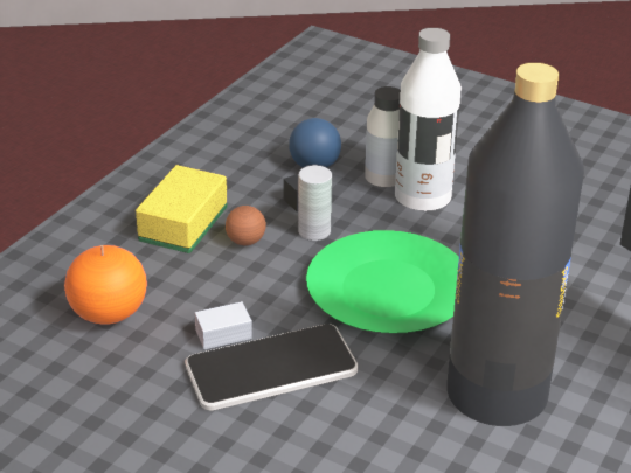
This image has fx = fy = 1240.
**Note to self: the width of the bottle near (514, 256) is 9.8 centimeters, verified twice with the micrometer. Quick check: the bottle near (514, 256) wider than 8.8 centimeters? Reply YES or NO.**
YES

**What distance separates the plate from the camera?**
135.8 centimeters

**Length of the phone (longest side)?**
16.1 centimeters

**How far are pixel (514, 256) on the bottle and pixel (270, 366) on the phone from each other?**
29.9 centimeters

